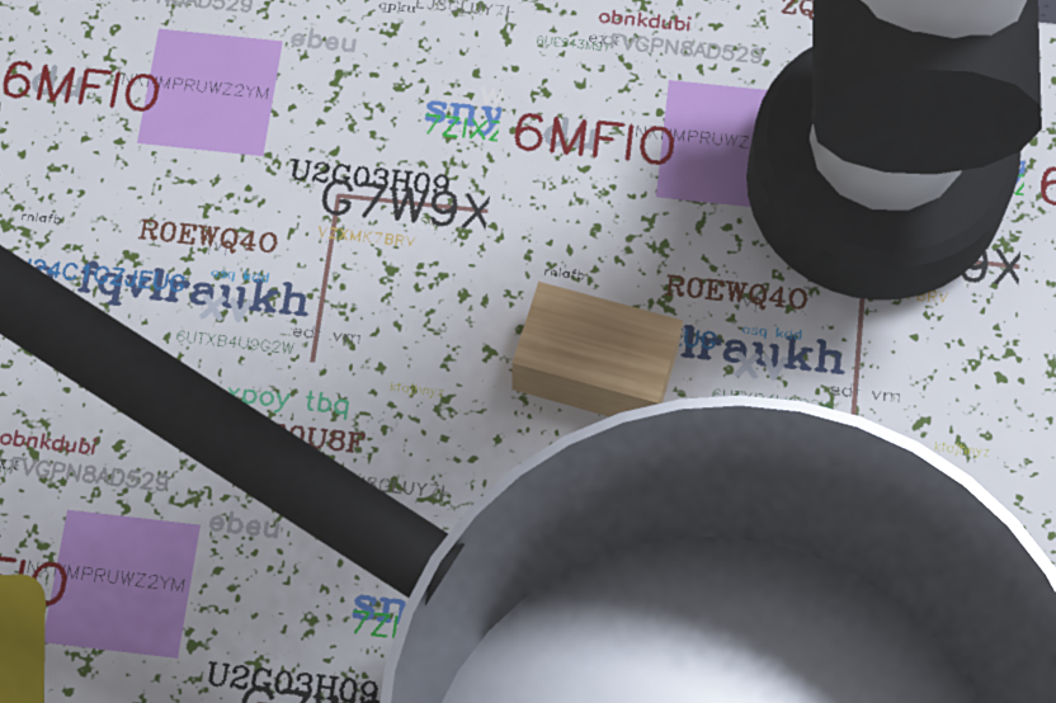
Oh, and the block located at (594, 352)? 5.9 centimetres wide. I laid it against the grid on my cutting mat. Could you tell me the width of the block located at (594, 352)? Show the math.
True size ≈ 5.9 cm (as stated)
There's nothing to calculate: the width is 5.9 cm.
